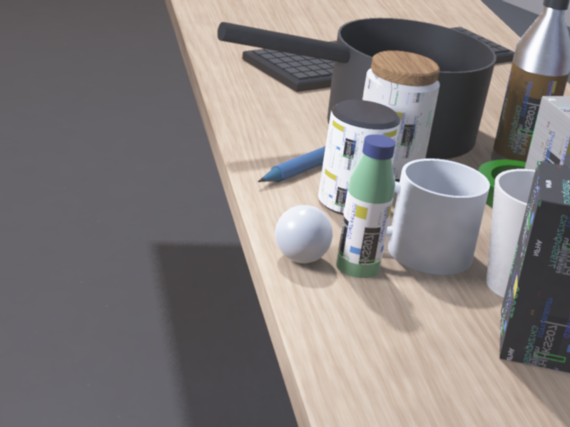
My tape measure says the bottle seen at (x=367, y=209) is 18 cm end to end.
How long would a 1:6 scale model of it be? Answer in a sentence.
It works out to 3 cm.
